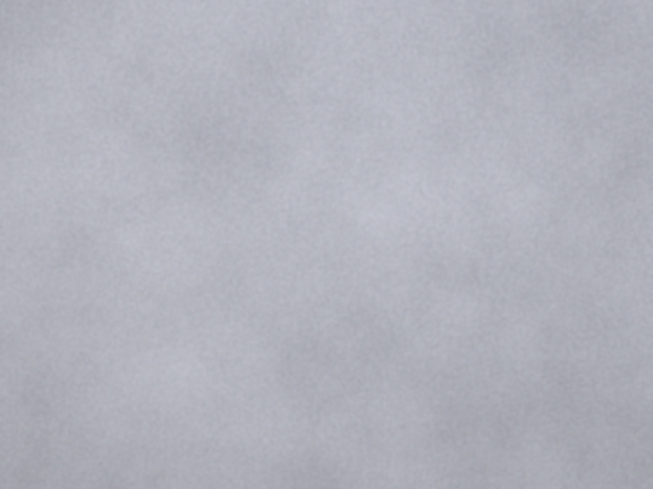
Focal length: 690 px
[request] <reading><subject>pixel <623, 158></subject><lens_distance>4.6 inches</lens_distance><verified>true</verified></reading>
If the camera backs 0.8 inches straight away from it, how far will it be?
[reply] 5.4 inches
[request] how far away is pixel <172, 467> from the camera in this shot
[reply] 5 inches
